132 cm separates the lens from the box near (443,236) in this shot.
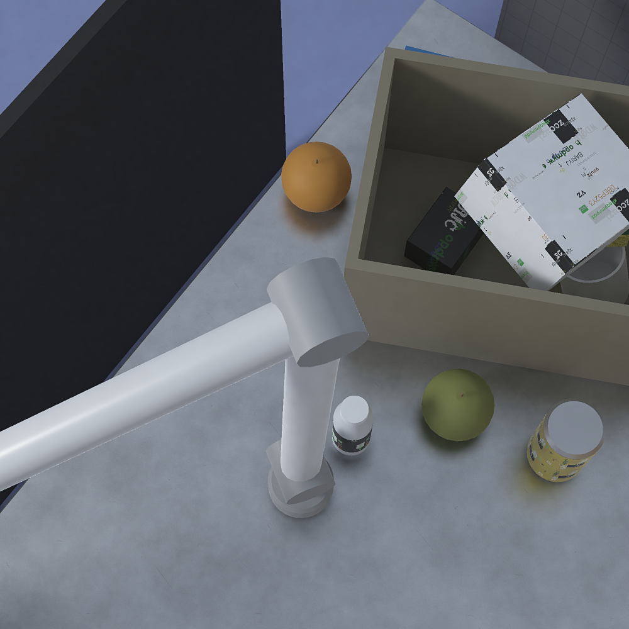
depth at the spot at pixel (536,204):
115 cm
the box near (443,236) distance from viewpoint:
132 cm
